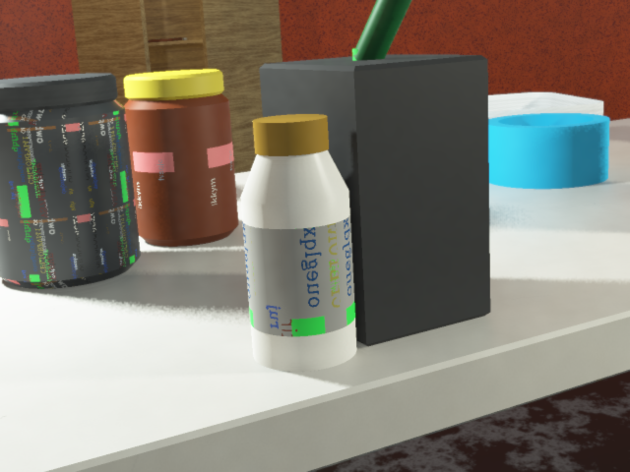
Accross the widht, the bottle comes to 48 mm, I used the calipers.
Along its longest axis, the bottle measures 115 mm.
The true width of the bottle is 48 mm.
